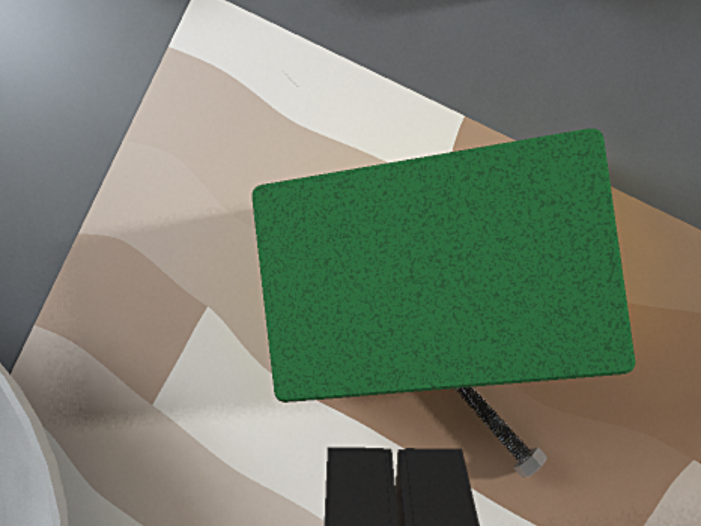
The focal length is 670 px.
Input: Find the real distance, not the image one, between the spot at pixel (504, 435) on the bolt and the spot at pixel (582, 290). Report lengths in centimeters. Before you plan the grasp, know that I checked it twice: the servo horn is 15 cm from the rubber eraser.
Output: 6.2 cm
